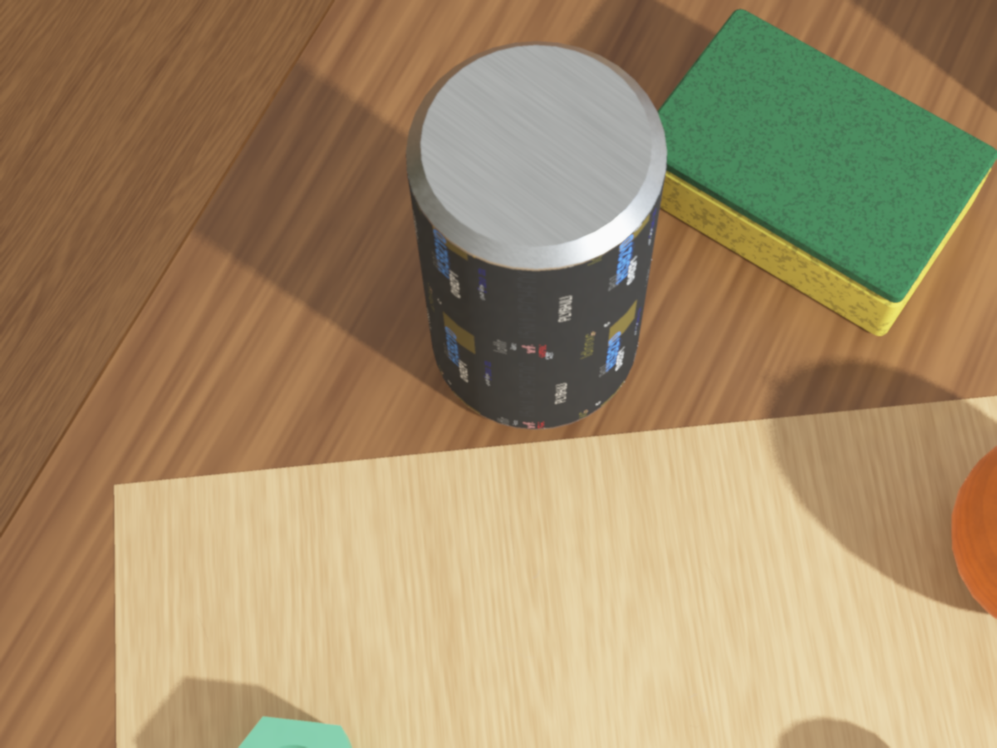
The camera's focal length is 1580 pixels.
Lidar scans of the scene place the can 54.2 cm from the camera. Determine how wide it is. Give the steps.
Distance from the camera = 54.2 cm (as stated)
Endpoints: (413, 215), (652, 253)
Size in pixels = sqrt((652 - 413)^2 + (253 - 215)^2) = 242 px
Physical size = distance from the camera * size in pixels / focal length = 54.2 * 242 / 1580 = 8.3 cm
